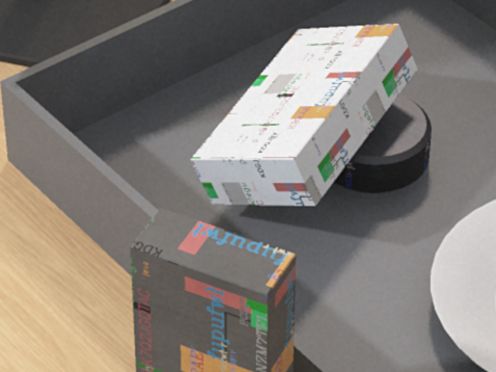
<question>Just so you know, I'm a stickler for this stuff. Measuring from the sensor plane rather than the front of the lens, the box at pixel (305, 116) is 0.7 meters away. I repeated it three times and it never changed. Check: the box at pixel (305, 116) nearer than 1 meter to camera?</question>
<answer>yes</answer>
